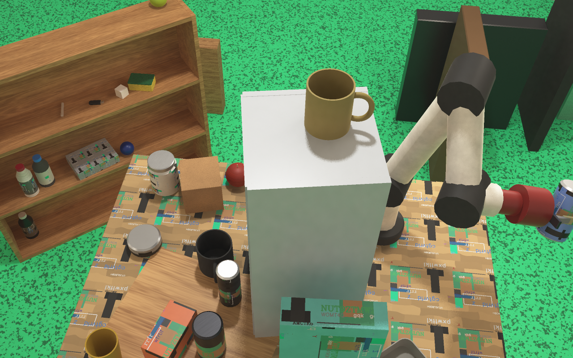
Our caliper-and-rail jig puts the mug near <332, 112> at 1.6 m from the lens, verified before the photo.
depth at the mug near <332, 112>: 1.6 m.
